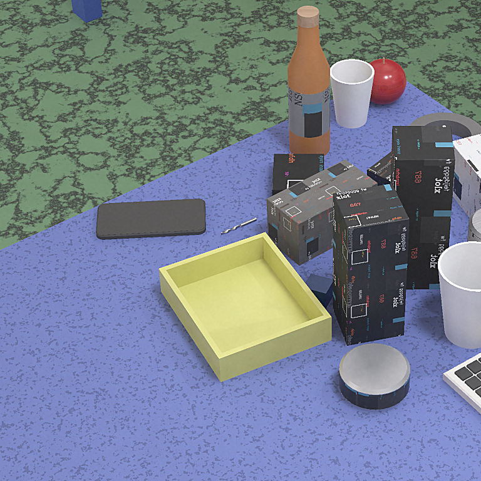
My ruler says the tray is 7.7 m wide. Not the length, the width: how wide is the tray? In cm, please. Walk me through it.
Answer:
7.7 m can't be right, so I'll go by the picture.
Distance ≈ 176.3 cm
Edges: (184, 327), (304, 281)
Size in pixels = sqrt((304 - 184)^2 + (327 - 281)^2) = 129 px
Focal length ≈ 1400 px
Real size = distance * size in pixels / focal length = 176.3 * 129 / 1400 = 16.2 cm
